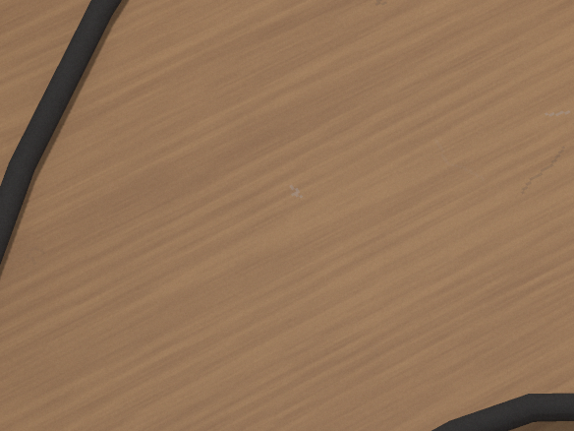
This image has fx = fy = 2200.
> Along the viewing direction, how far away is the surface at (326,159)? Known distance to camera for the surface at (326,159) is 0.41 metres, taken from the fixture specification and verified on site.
0.41 metres
